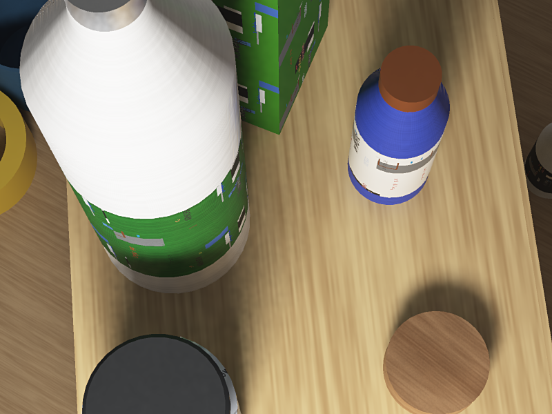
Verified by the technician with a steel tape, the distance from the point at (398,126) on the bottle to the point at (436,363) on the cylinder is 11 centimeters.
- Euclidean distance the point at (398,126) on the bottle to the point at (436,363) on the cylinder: 11 centimeters
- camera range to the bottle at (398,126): 49 centimeters
